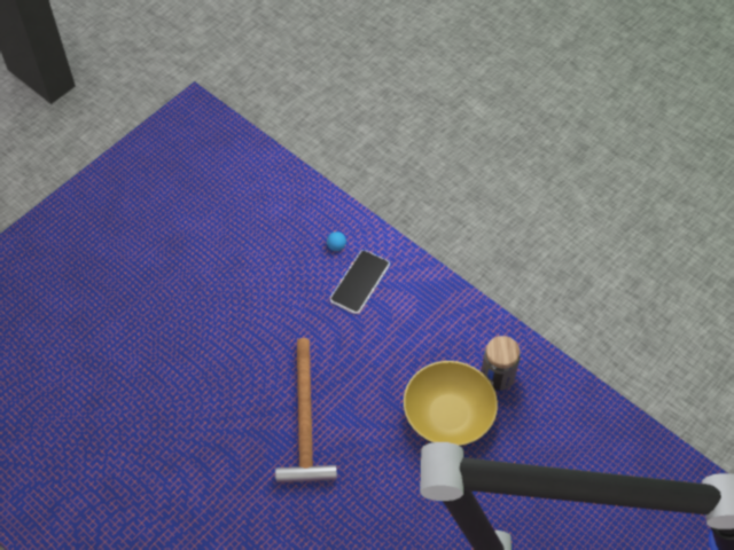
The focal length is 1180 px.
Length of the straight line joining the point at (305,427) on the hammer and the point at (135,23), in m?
2.14 m.
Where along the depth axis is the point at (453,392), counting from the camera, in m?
2.25 m.
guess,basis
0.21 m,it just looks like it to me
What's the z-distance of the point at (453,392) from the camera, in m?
2.25 m.
